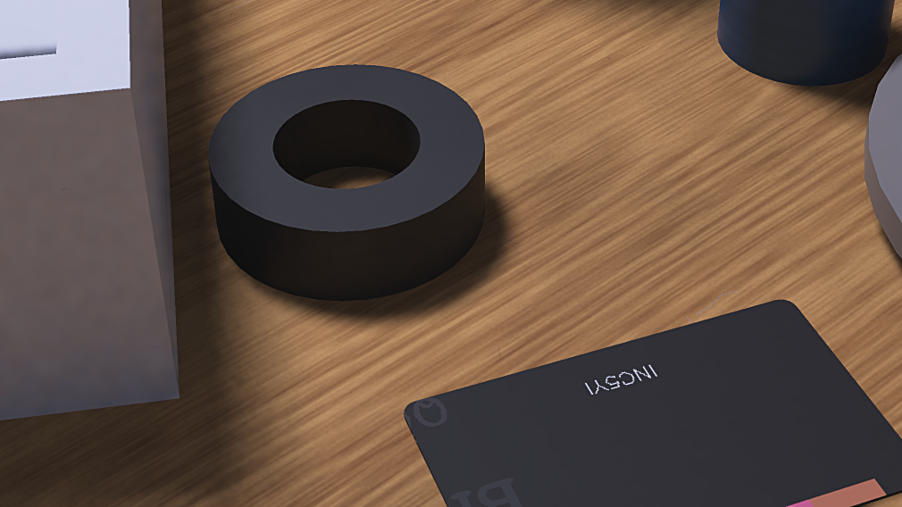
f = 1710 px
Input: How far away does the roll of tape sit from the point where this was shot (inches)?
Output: approximately 13.7 in
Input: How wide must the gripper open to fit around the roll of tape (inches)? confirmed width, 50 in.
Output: Roughly 2.3 in. The 50 in figure must have the wrong number or unit.
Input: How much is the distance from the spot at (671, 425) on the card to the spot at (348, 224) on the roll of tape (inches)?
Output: approximately 3 in
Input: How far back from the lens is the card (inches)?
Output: approximately 12.9 in
